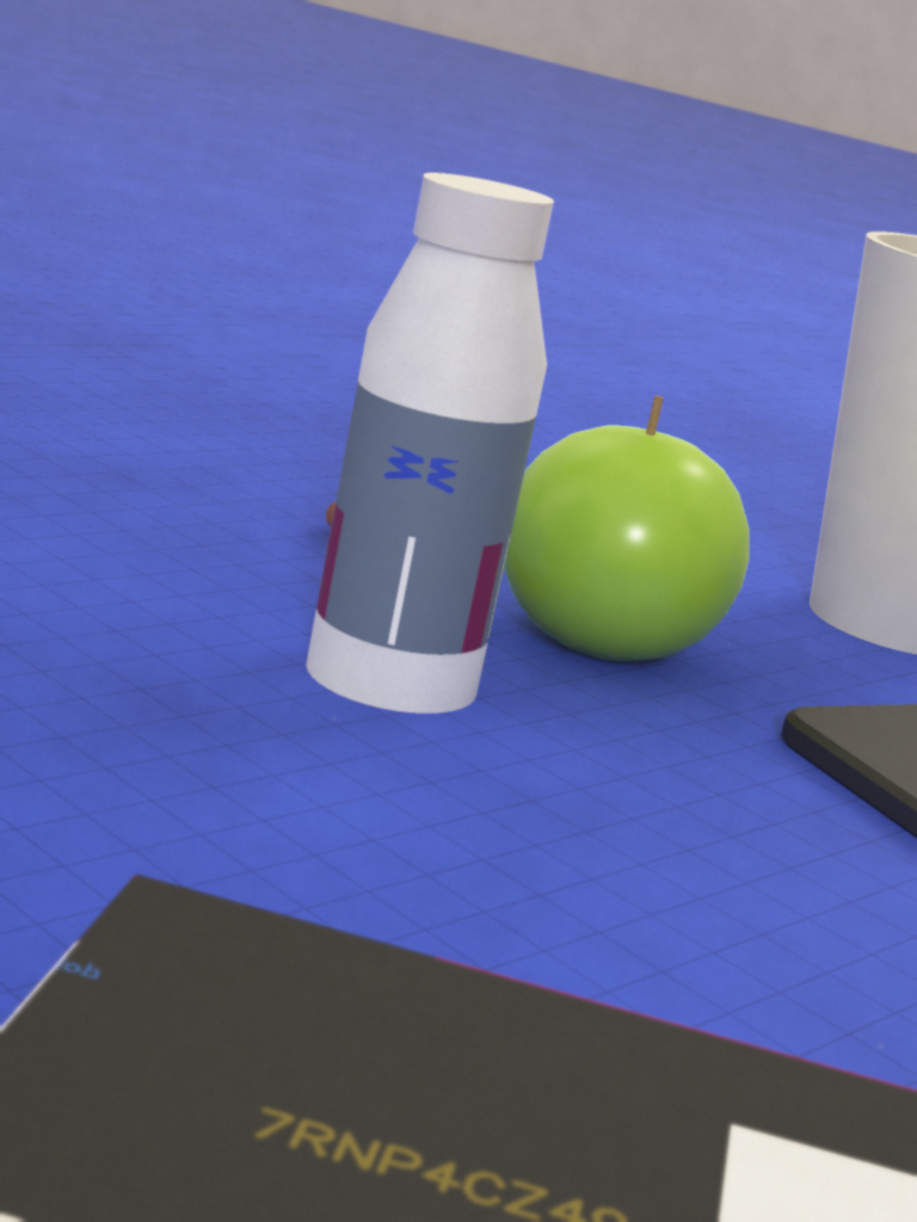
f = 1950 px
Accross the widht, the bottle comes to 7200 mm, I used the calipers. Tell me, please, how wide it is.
It looks closer to 42 mm, so I'd double-check that 7200 mm.
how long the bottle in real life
Roughly 124 mm.
